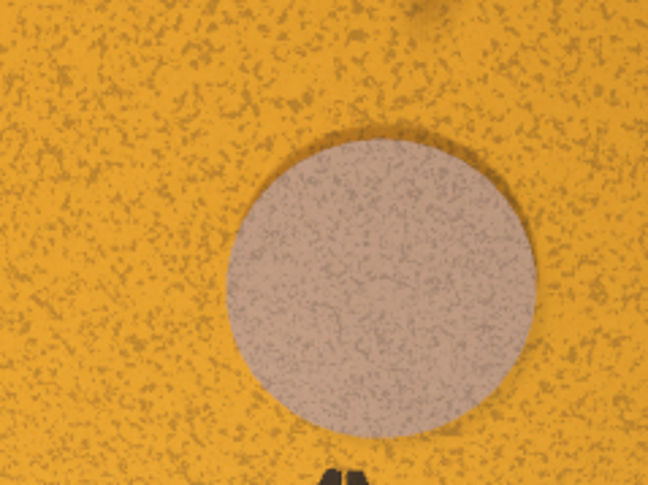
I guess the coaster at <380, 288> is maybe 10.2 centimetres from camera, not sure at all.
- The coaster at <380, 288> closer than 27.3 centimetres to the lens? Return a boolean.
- True
